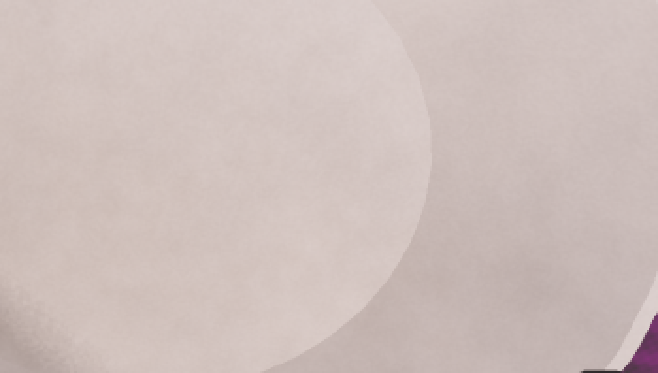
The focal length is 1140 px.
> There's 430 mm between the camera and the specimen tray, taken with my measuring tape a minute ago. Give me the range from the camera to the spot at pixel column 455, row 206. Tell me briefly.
Maybe 200 mm.
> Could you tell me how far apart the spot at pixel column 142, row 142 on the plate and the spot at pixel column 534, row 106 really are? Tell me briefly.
approx 63 mm
